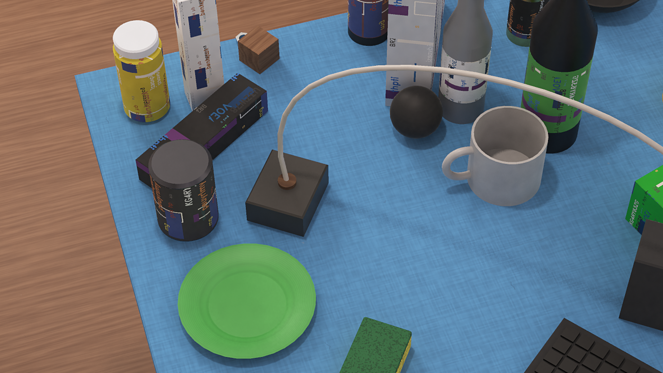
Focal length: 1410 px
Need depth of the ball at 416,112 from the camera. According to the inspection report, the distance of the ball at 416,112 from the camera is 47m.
Roughly 1.74m. The 47m figure must have the wrong number or unit.
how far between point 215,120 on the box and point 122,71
About 0.13m apart.
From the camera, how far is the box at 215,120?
Close to 1.76m.
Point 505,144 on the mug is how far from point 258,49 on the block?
It comes to 0.34m.
